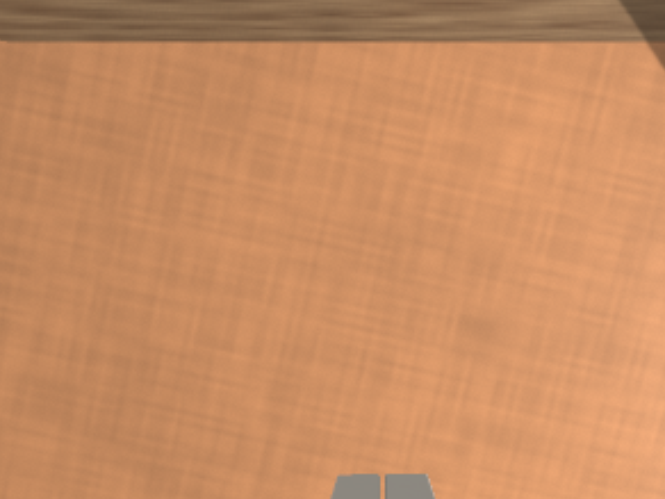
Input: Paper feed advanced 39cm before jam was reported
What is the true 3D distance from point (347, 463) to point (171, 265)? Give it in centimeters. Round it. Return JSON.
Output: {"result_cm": 7}
